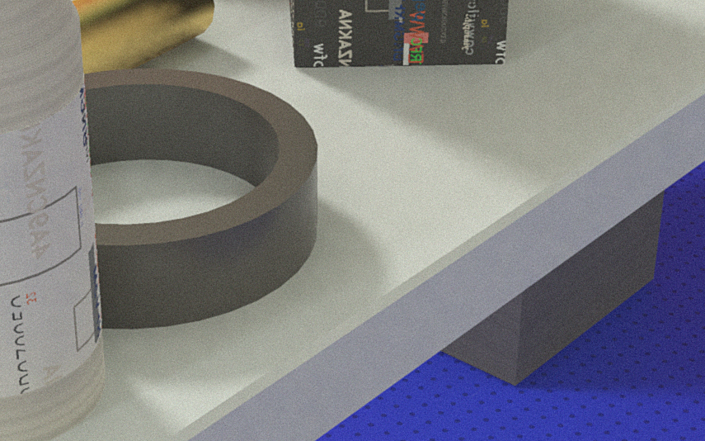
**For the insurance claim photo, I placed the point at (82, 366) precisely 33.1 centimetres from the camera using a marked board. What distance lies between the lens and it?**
33.1 centimetres

